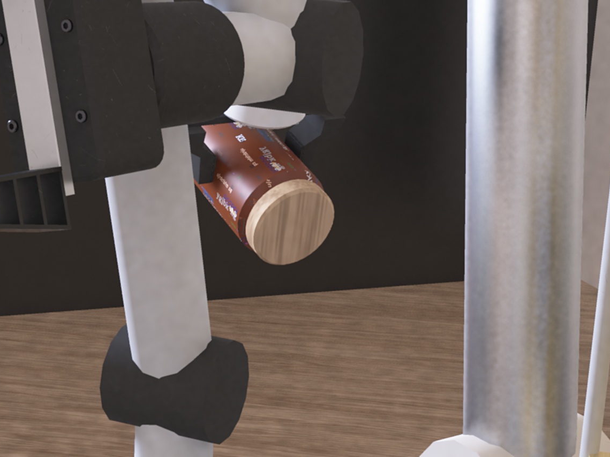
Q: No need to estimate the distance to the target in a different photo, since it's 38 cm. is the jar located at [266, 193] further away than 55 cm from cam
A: yep
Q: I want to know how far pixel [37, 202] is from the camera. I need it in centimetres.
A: 50
